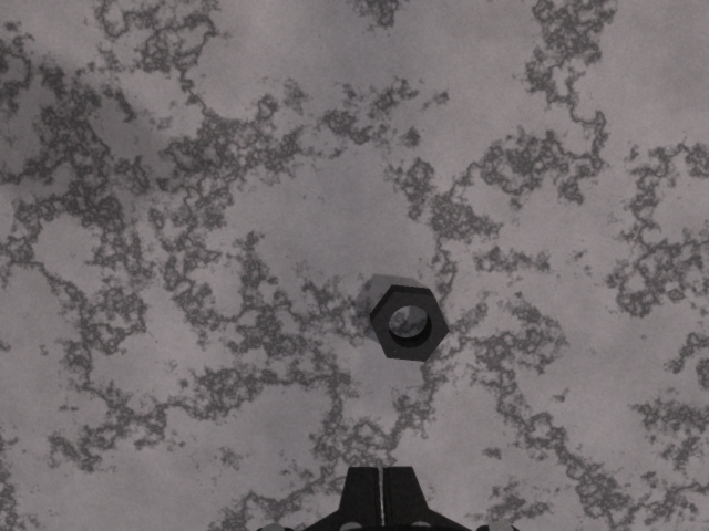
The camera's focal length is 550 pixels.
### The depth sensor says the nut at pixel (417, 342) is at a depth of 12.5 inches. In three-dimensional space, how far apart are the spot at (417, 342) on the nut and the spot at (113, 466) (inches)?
8.1

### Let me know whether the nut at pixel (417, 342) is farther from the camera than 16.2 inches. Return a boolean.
false

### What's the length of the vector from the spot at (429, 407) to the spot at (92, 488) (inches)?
8.6

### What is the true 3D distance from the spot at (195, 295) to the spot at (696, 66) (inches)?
12.3

